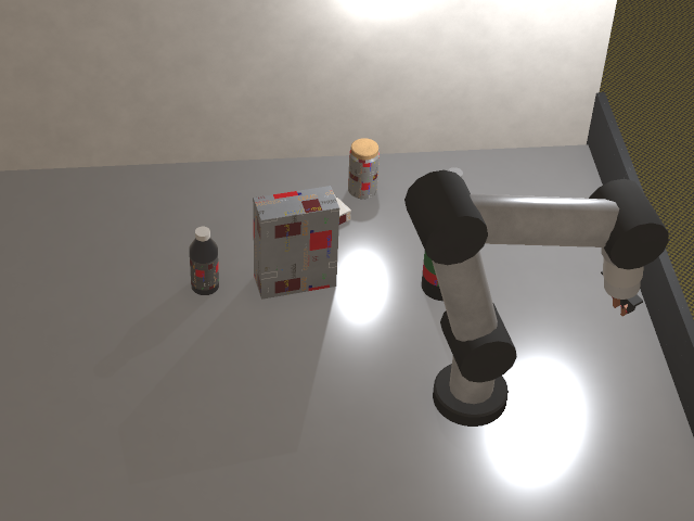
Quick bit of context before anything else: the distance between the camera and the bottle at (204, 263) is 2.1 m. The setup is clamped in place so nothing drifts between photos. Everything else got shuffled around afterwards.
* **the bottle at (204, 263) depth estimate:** 2.1 m
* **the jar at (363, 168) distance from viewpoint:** 2.26 m
